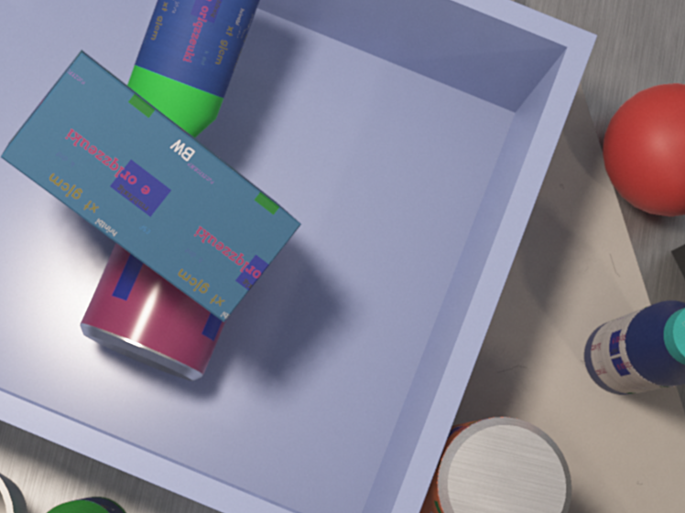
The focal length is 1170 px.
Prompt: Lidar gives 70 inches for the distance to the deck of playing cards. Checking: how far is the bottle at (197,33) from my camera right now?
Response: Around 23.3 inches

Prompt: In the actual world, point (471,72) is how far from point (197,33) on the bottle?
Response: Around 7.2 inches

